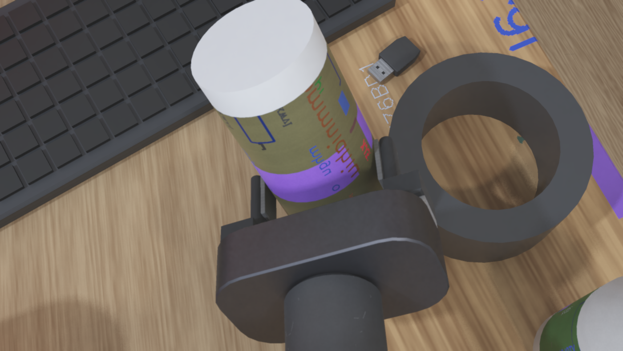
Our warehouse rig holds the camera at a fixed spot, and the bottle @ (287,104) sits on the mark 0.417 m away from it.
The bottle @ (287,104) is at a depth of 0.417 m.
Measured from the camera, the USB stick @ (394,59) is 0.657 m away.
